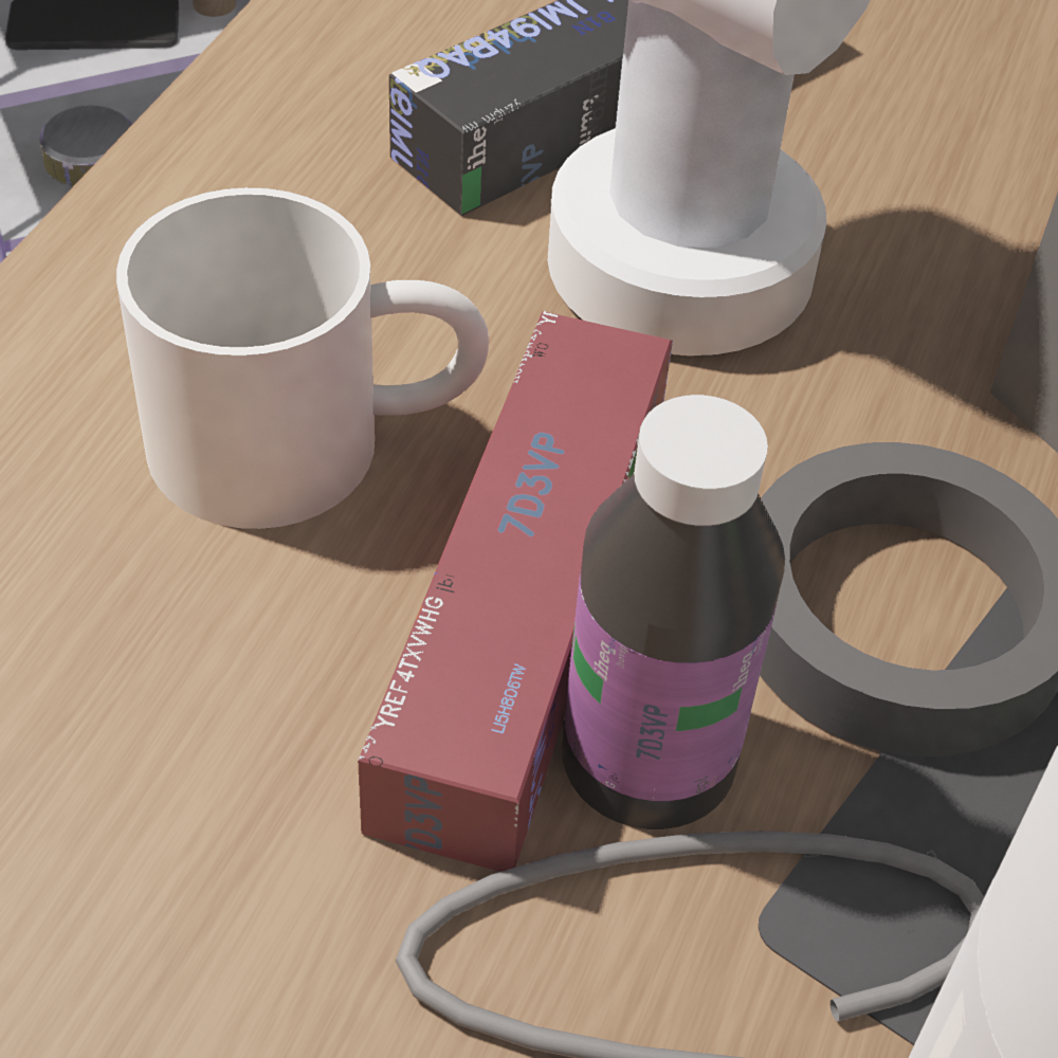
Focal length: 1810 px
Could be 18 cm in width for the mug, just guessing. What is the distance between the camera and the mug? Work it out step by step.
True size ≈ 9.5 cm
Edge pixels: (145, 449), (367, 251)
Size in pixels = √((367 - 145)² + (449 - 251)²) = 297 px
Depth = focal length × true size / size in pixels = 1810 × 9.5 / 297 = 57.9 cm
